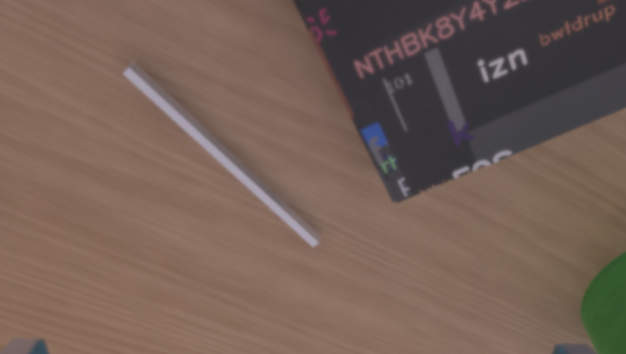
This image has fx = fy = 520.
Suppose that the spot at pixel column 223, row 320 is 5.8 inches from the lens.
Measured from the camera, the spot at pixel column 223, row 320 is 5.8 inches away.
